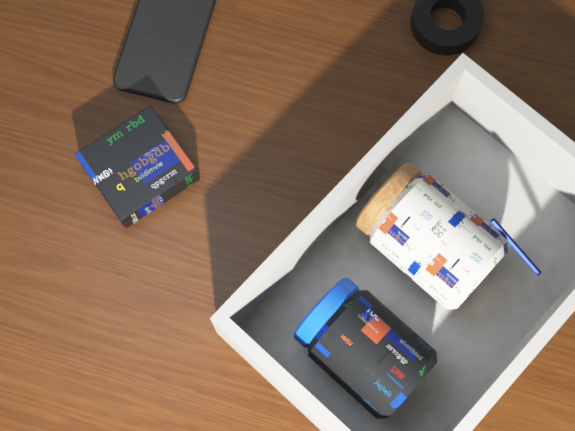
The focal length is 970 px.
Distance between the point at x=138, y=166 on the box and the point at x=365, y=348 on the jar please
My estimate is 25 centimetres.
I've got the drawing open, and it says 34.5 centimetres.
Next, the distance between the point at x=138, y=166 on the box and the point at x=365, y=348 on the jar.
34.5 centimetres
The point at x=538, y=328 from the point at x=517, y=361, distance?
Straight line: 4.9 centimetres.
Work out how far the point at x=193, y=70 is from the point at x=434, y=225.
It comes to 36.9 centimetres.
